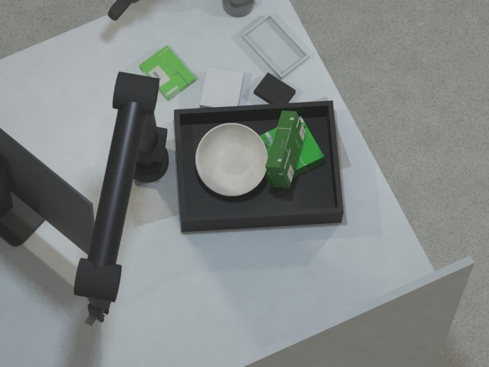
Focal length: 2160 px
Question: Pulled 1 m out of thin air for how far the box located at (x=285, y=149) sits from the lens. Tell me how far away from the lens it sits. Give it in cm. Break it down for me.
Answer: Real span ≈ 18.8 cm
Edges: (274, 185), (296, 112)
Span in pixels = sqrt((296 - 274)^2 + (185 - 112)^2) = 76 px
Distance from the camera = focal length * real span / span in pixels = 2160 * 18.8 / 76 = 534.3 cm
